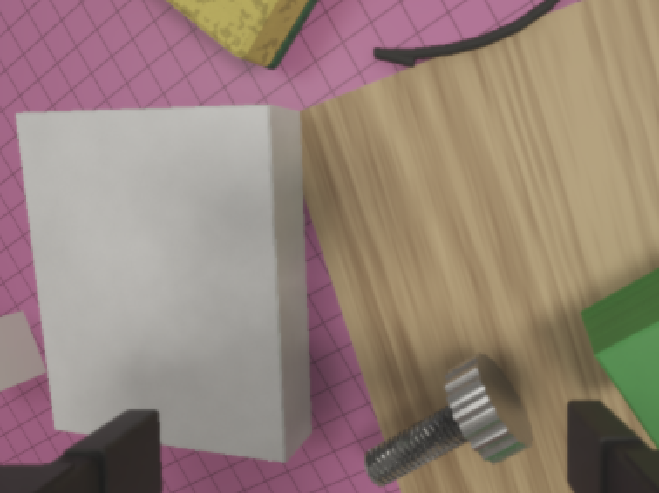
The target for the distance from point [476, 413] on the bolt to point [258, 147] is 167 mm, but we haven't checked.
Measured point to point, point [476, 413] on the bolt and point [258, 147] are 126 mm apart.
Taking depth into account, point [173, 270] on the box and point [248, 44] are 95 mm apart.
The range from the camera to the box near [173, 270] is 218 mm.
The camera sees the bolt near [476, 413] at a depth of 166 mm.
